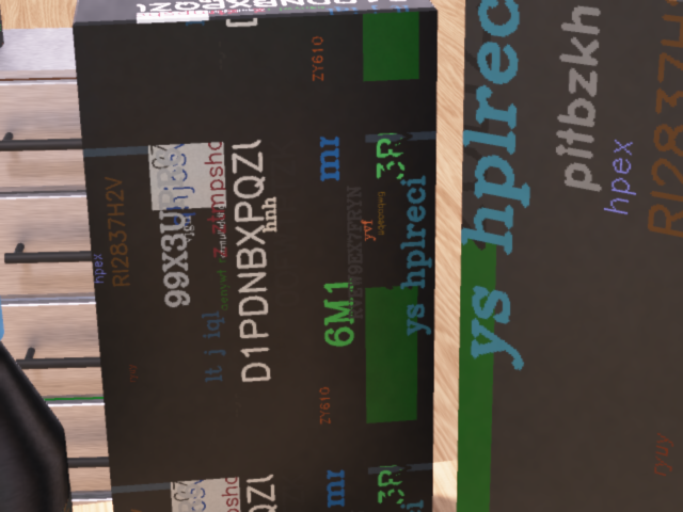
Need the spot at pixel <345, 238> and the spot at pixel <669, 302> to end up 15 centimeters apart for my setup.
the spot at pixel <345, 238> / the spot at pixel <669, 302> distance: 12.4 centimeters.
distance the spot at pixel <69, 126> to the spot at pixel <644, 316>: 117.4 centimeters.
